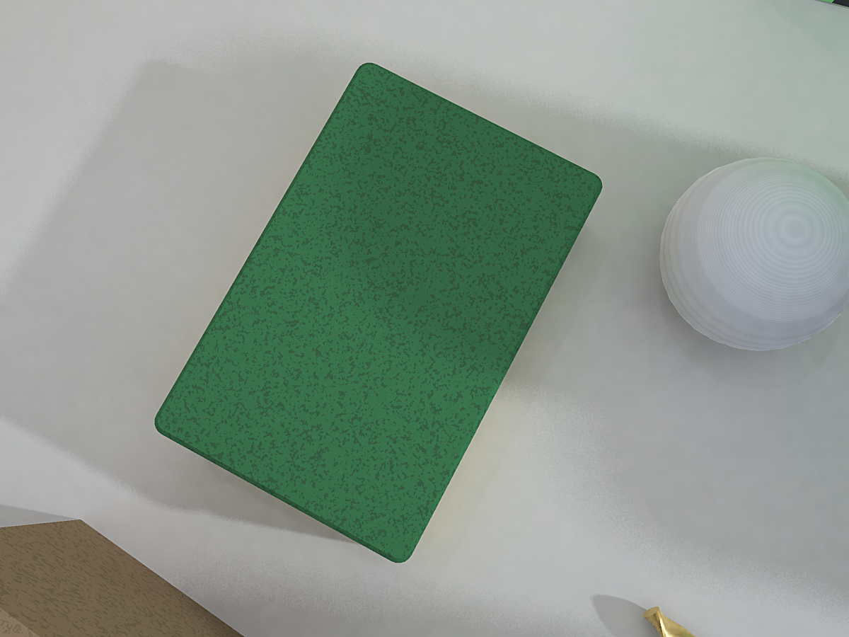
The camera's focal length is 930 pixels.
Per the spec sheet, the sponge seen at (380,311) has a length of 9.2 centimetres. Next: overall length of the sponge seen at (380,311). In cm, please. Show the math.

Actual span = 9.2 cm (from the question)
No estimate is needed, so the answer is 9.2 cm.
